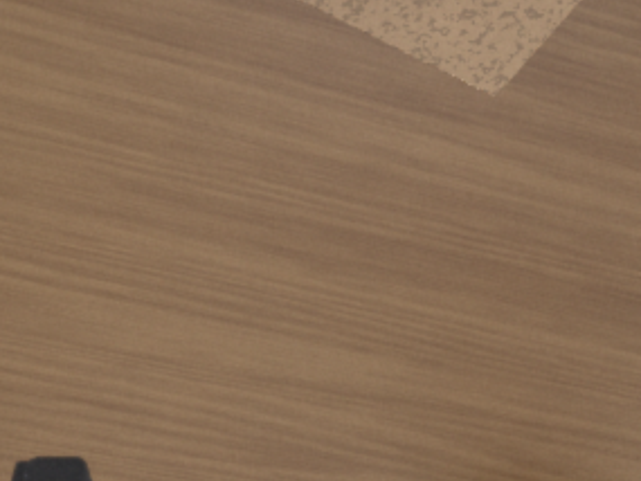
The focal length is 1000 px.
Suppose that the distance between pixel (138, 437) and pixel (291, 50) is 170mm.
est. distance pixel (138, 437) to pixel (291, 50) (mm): 170
